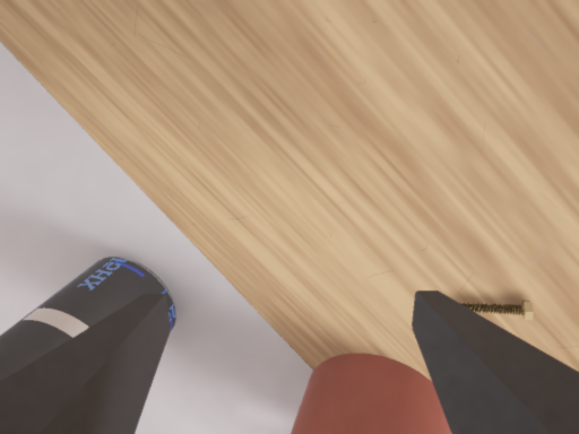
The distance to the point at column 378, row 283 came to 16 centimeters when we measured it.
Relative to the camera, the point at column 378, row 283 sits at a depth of 16 centimeters.
